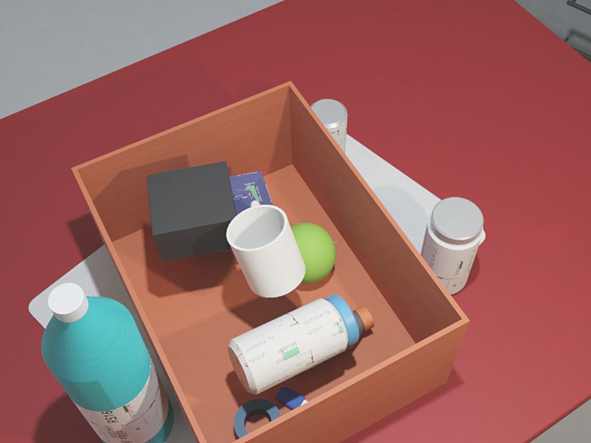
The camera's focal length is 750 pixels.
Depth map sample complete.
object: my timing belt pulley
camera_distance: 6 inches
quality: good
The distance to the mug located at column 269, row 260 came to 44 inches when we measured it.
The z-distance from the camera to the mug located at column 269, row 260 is 44 inches.
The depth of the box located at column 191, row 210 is 46 inches.
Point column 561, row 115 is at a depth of 63 inches.
